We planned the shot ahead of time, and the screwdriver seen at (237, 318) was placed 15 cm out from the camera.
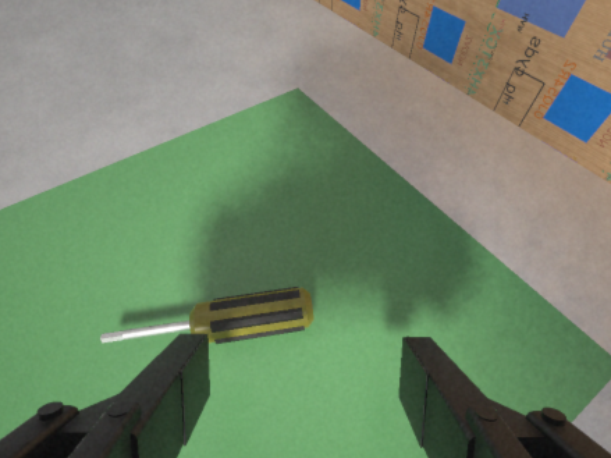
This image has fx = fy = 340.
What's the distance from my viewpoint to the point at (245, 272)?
Approximately 18.6 cm.
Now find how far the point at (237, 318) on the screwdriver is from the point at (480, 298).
Approximately 12.4 cm.
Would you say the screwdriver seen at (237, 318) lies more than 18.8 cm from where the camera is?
No.
